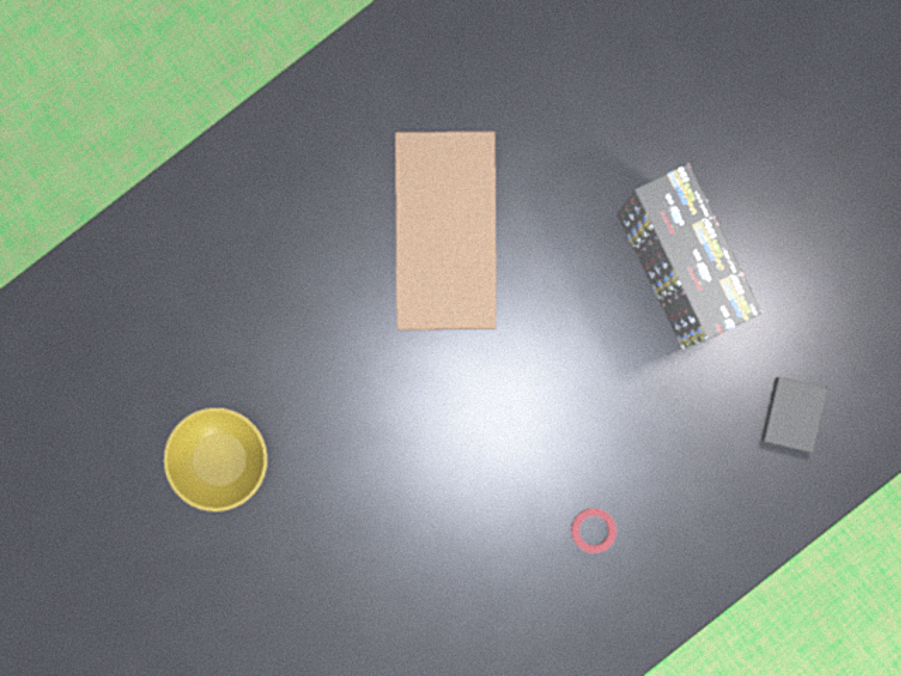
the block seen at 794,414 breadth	0.06m
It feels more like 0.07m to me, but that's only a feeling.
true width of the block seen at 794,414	0.06m
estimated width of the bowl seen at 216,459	0.11m
